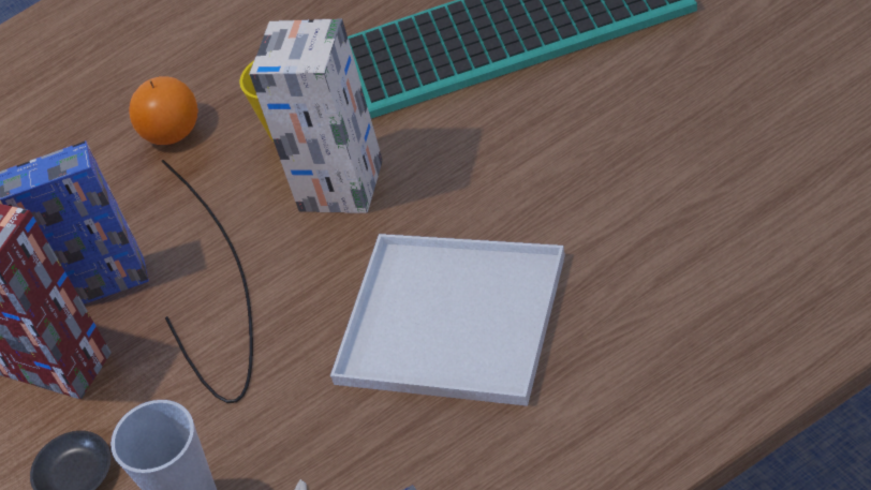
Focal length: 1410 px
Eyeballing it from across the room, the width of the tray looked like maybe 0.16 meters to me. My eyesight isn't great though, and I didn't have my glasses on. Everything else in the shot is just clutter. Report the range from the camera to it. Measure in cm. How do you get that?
True size ≈ 18.2 cm
Opposite edges: (355, 305), (546, 326)
Apparent size = √((546 − 355)² + (326 − 305)²) = 192 px
Depth = focal length × true size / apparent size = 1410 × 18.2 / 192 = 133.7 cm
